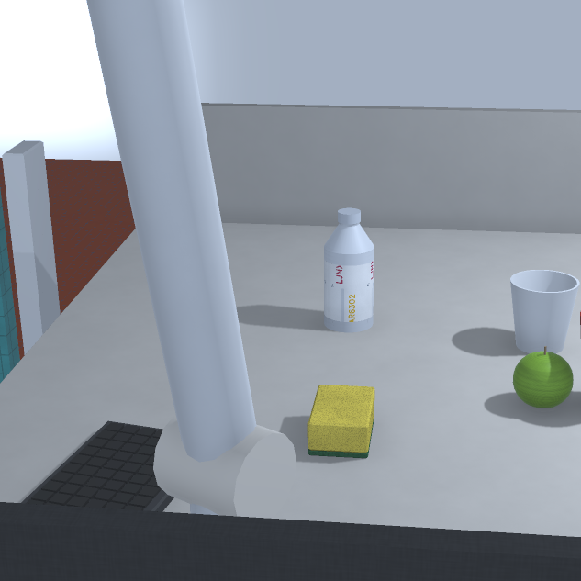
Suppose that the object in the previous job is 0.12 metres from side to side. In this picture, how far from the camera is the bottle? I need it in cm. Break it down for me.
Actual size: about 6.3 cm
Edges: (324, 270), (373, 270)
Size in pixels = 373 - 324 = 49 px
Focal length: about 1160 px
Depth = focal length * actual size / size in pixels = 1160 * 6.3 / 49 = 149.1 cm
